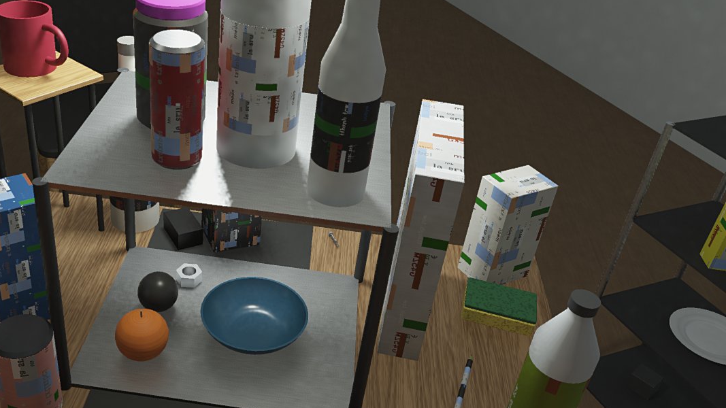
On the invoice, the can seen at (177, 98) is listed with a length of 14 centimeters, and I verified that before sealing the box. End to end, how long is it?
14 centimeters

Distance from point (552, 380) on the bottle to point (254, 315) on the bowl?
39.7 centimeters

